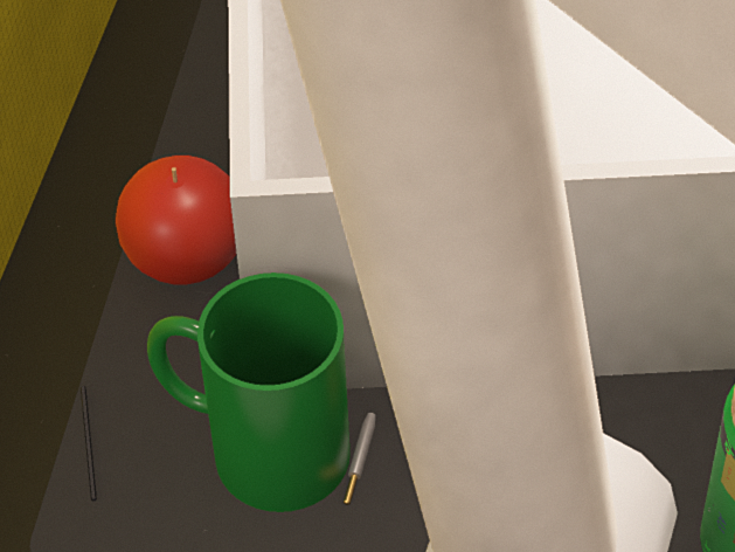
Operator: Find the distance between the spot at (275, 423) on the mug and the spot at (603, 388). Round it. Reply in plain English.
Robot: About 21 centimetres apart.
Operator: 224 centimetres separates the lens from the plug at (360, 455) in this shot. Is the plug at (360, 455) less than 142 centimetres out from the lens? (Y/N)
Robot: N
